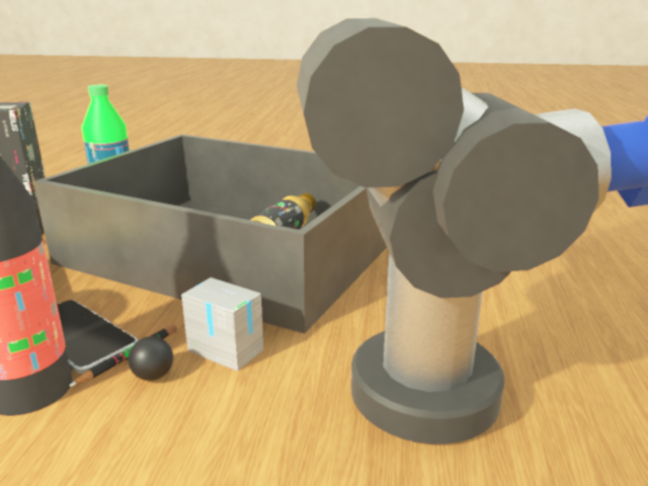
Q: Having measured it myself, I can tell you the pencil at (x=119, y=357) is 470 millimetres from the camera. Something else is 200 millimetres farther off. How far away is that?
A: 670 millimetres
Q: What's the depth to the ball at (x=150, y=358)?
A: 434 millimetres
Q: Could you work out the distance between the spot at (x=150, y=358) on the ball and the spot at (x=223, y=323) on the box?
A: 60 millimetres
